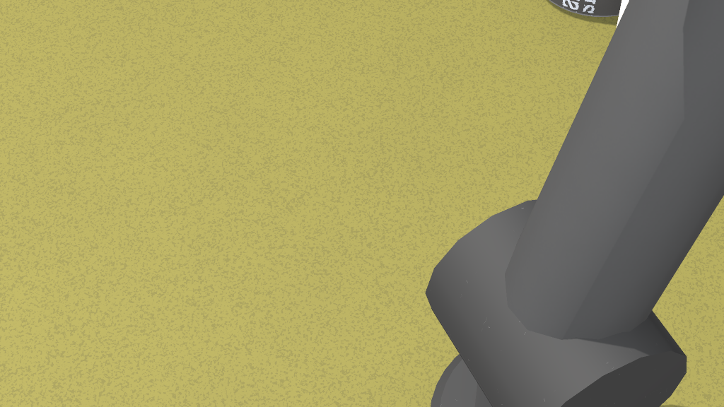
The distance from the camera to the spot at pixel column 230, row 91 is 64 centimetres.
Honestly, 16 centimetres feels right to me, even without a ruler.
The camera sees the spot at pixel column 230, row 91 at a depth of 64 centimetres.
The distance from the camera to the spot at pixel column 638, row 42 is 32 centimetres.
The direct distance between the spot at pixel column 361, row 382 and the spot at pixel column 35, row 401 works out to 14 centimetres.
